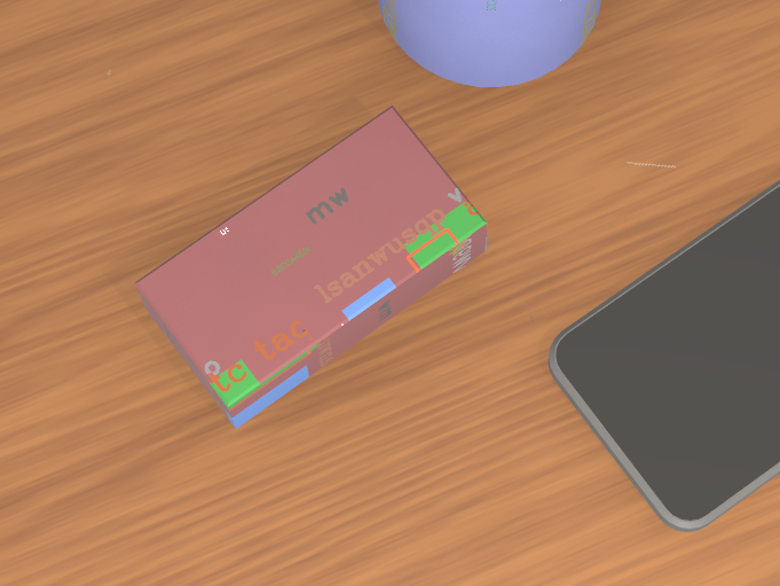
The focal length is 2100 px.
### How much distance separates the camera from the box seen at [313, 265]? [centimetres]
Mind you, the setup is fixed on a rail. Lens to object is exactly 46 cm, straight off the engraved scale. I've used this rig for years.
From what you told me, 46 cm.

